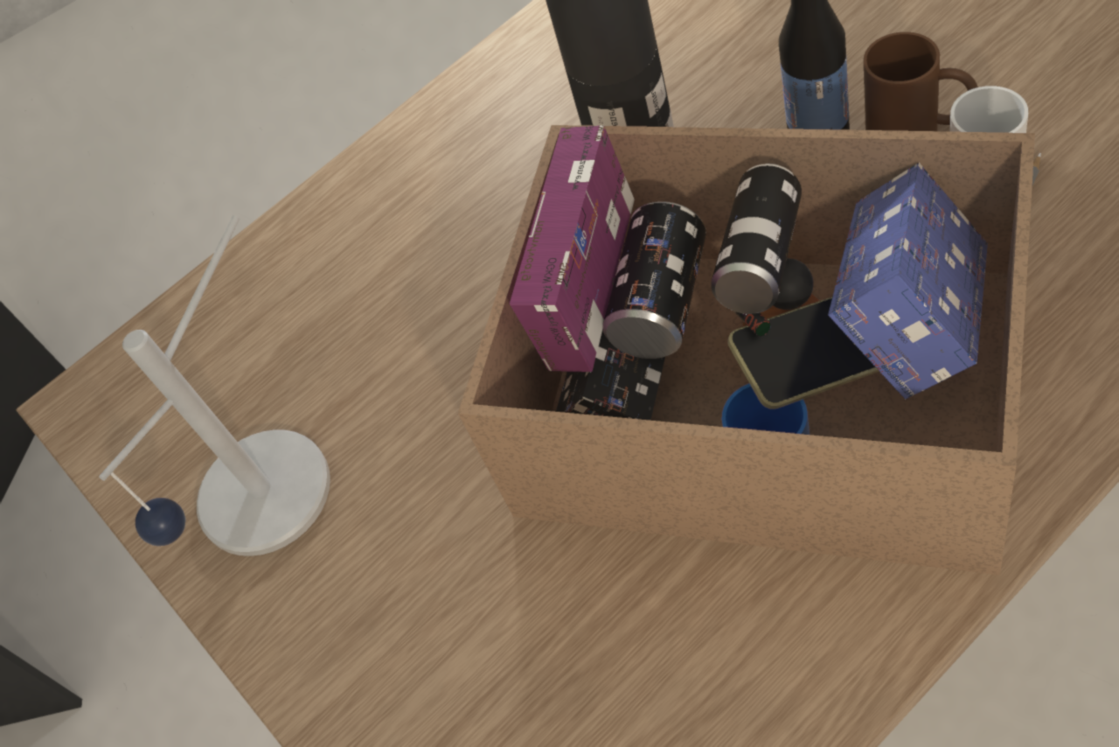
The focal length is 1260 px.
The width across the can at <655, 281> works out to 0.06 metres.
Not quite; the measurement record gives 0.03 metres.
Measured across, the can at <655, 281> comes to 0.03 metres.
